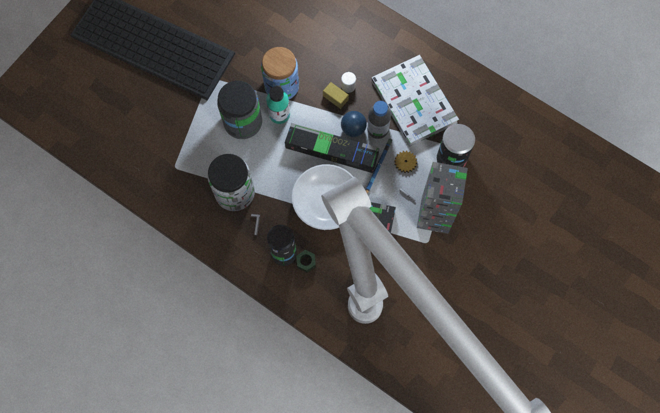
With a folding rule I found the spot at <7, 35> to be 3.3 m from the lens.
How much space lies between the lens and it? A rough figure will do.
3.3 m
